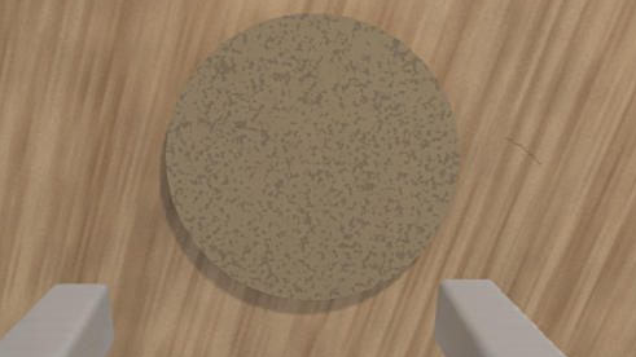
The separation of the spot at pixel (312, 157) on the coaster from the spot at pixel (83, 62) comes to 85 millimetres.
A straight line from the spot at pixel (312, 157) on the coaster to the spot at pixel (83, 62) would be 85 millimetres long.
